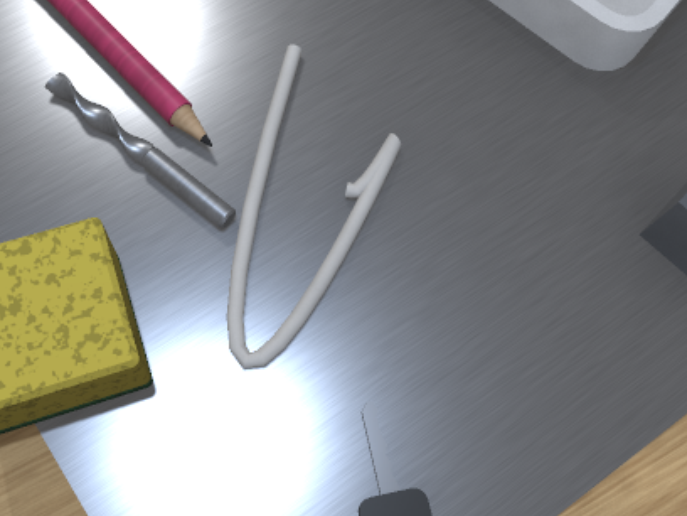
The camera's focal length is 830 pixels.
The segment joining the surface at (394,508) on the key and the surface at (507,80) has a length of 190 mm.
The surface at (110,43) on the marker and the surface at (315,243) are 120 mm apart.
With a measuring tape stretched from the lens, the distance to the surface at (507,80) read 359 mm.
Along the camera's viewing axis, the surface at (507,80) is 359 mm out.
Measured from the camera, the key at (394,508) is 292 mm away.
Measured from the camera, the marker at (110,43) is 333 mm away.
